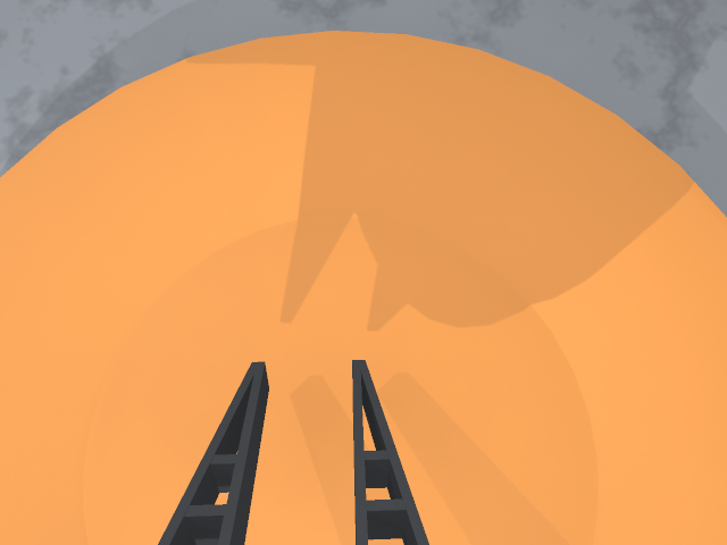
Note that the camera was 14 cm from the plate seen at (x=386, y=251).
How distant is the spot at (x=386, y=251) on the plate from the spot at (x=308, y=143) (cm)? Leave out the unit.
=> 4.1
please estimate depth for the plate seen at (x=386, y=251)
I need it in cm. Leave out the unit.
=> 14
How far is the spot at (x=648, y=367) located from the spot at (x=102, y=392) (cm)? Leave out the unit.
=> 15.6
